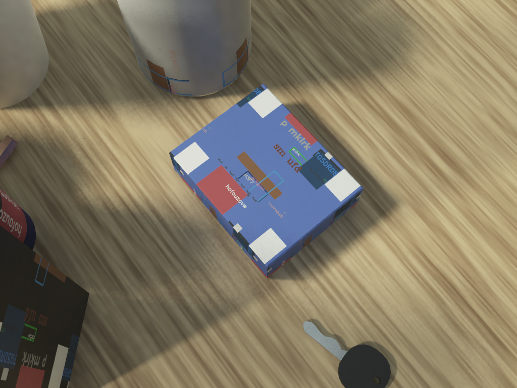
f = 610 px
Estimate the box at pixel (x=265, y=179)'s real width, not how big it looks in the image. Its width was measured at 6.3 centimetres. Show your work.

Actual size ≈ 6.3 cm (as stated)
So the width is 6.3 cm.
